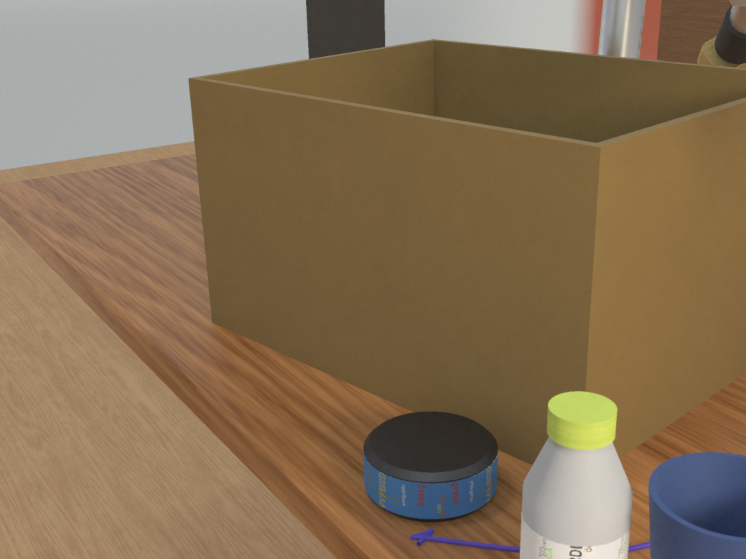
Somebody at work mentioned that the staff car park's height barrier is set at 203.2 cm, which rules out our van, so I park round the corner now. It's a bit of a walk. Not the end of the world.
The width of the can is 8.2 cm.
